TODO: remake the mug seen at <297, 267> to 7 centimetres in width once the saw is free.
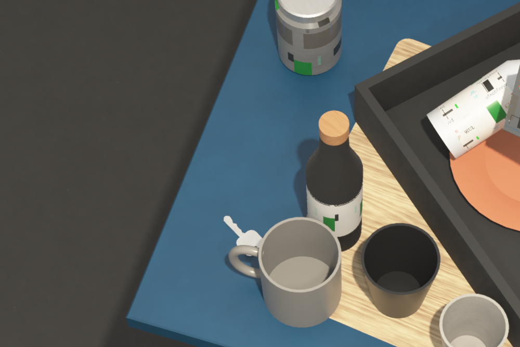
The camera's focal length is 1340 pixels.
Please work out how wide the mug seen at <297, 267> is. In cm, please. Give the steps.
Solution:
Distance from the camera ≈ 142.3 cm
Edge pixels: (263, 296), (337, 237)
Size in the image = √((337 - 263)² + (296 - 237)²) = 95 px
True size = distance from the camera · size in the image / focal length = 142.3 · 95 / 1340 = 10.1 cm
